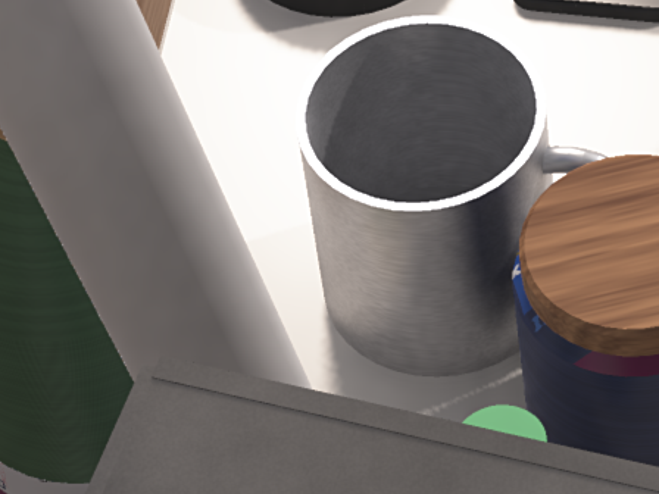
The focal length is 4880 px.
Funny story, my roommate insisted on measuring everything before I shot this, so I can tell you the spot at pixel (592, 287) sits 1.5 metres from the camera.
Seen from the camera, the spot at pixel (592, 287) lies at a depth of 1.5 metres.
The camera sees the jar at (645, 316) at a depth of 1.49 metres.
